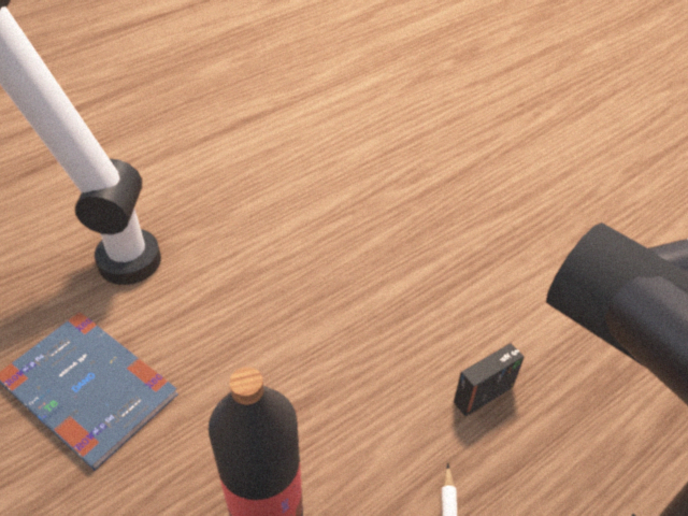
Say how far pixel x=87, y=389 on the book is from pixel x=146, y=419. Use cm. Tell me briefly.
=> Approximately 9.6 centimeters.
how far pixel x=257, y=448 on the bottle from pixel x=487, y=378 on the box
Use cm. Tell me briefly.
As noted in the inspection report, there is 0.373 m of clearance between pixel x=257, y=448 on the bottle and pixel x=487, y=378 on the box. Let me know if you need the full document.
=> 37.3 centimeters
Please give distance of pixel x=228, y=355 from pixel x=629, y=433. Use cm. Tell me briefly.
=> It comes to 56.7 centimeters.
